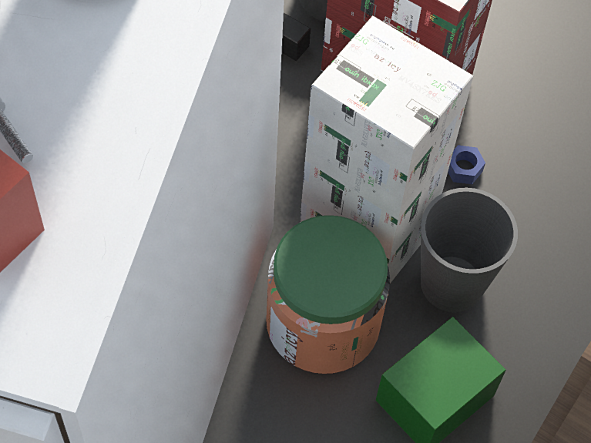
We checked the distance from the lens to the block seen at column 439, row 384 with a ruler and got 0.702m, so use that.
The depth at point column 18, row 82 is 0.457m.
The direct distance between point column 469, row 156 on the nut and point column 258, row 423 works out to 0.204m.
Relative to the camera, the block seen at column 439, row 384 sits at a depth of 0.702m.
